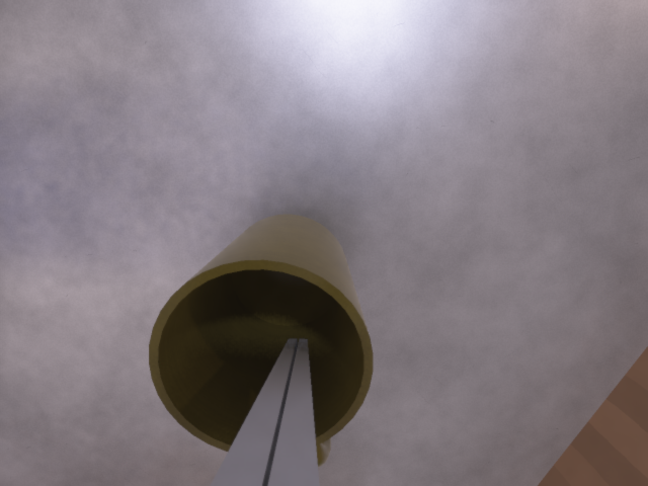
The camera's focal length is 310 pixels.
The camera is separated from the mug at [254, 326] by 18.2 cm.
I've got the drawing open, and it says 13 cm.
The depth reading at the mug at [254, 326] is 13 cm.
